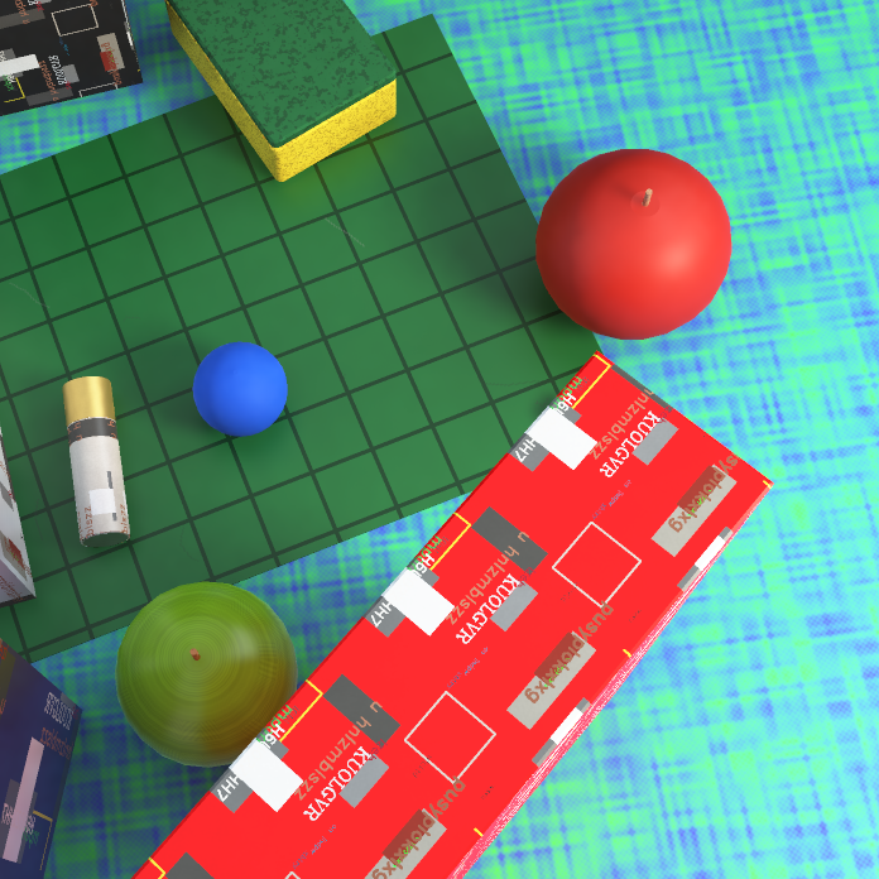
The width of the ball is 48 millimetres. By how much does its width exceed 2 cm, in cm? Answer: It works out to 2.8 cm.
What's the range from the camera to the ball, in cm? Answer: It's 80.3 cm away.
